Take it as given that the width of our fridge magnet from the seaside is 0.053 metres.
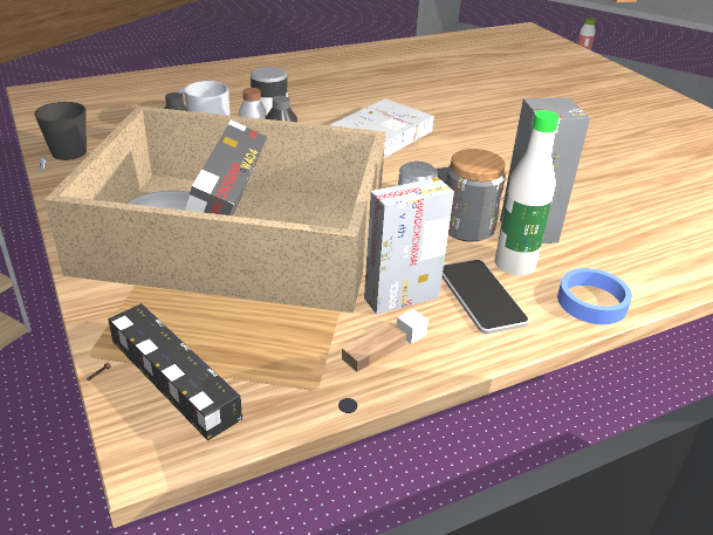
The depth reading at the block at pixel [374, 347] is 0.852 metres.
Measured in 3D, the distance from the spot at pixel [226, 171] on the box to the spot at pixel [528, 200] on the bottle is 0.401 metres.
